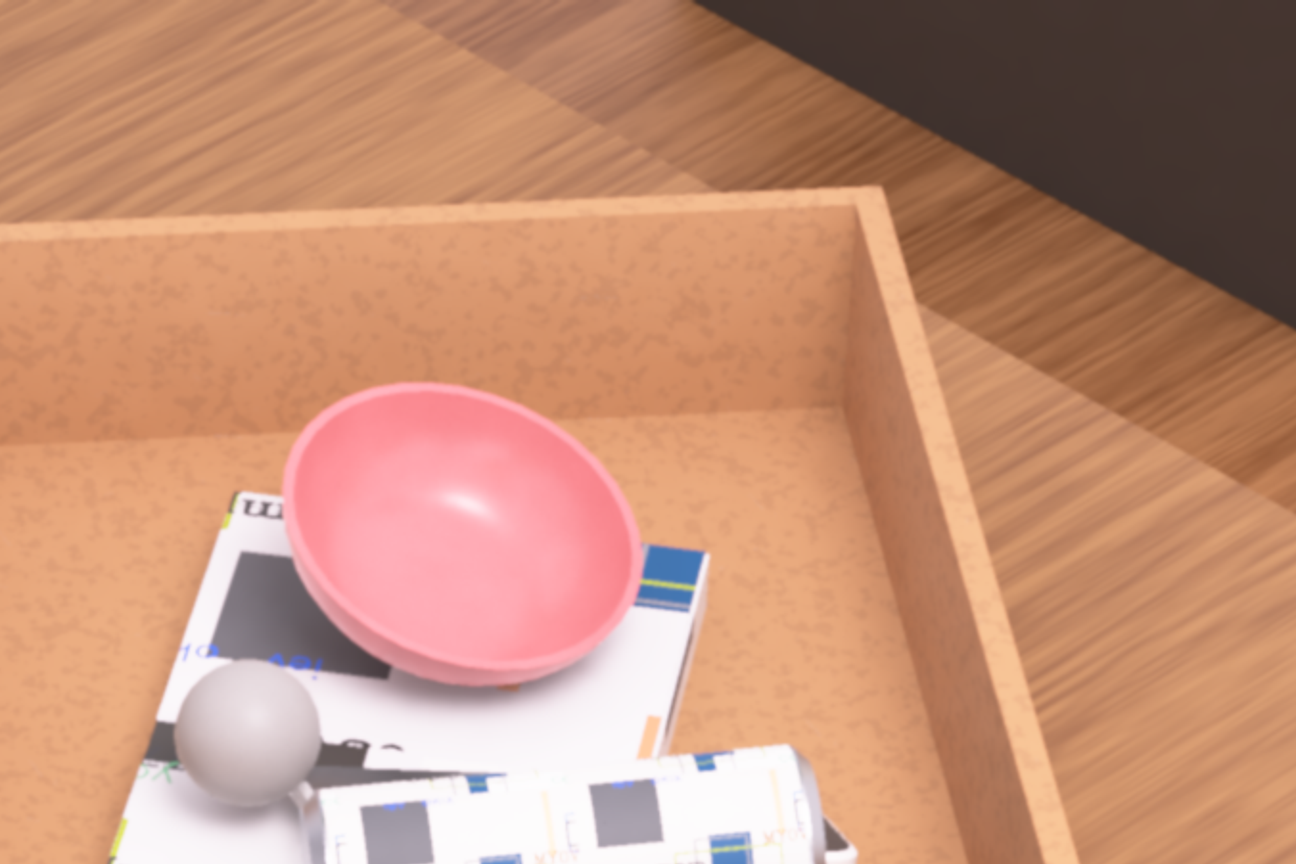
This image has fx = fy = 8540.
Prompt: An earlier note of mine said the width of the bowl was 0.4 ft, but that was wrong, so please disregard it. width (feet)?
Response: Just about 0.3 ft.

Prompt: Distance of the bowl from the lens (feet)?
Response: About 7.9 ft from the camera.

